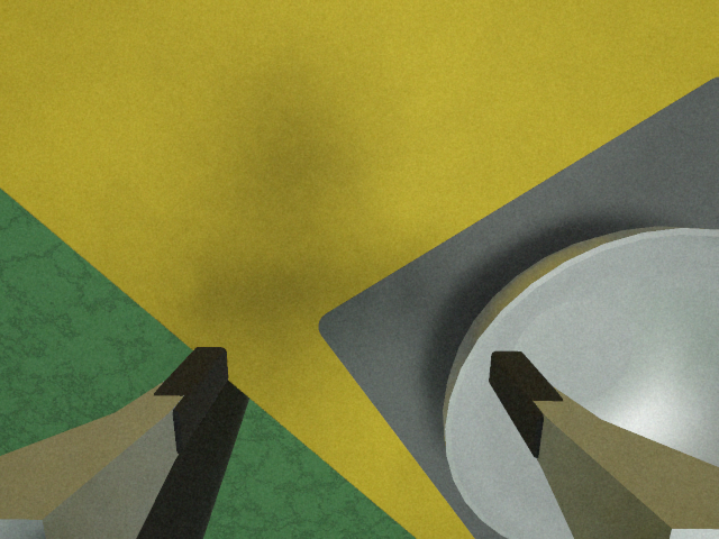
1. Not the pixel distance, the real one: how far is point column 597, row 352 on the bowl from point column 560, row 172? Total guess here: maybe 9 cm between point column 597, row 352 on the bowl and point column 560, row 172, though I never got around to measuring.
Point column 597, row 352 on the bowl and point column 560, row 172 are 12 cm apart.
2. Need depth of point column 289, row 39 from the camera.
The z-distance from the camera to point column 289, row 39 is 20 cm.
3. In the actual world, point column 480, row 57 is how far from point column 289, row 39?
A straight line from point column 480, row 57 to point column 289, row 39 would be 10 cm long.
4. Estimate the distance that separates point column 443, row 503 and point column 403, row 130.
A straight line from point column 443, row 503 to point column 403, row 130 would be 27 cm long.
